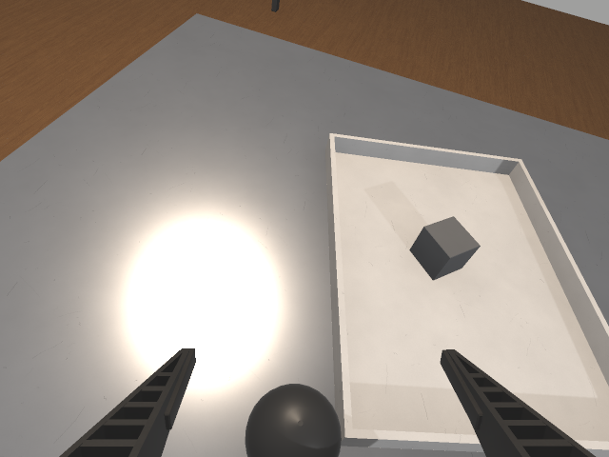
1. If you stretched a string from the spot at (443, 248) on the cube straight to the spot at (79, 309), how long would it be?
290 millimetres.
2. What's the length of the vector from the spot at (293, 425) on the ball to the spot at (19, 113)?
1998 millimetres.
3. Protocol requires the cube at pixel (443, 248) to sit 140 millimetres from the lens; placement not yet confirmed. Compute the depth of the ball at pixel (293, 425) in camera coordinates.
209 millimetres.
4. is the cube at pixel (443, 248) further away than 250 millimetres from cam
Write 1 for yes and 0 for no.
1
